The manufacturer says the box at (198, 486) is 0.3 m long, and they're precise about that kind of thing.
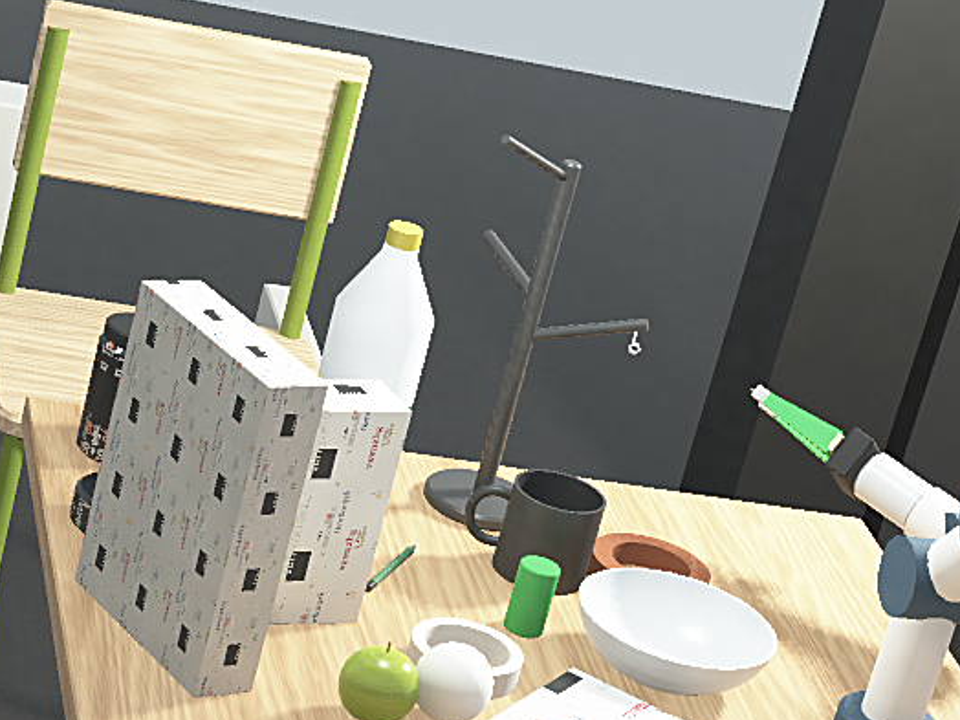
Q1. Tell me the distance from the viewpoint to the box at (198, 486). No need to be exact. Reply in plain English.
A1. It's 2.6 m away.

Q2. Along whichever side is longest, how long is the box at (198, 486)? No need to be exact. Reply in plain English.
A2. I'll go with the given 0.3 m.

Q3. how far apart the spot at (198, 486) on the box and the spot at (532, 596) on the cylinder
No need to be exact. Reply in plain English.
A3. 0.4 m

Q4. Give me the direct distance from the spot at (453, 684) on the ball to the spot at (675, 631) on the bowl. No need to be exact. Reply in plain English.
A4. Straight line: 0.4 m.

